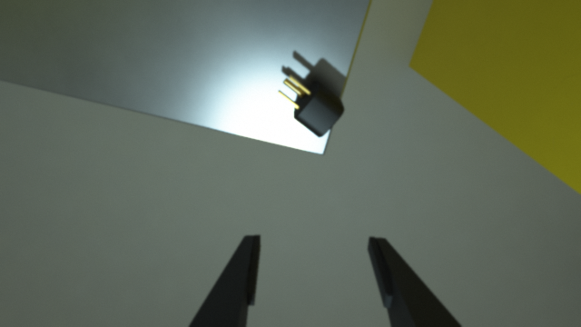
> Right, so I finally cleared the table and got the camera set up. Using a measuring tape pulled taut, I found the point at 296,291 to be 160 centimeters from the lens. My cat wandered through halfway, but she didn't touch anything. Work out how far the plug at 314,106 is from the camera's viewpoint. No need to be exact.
Approx. 29 centimeters.
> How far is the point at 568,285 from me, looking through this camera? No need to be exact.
Approx. 156 centimeters.
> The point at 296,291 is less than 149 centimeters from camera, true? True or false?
False.
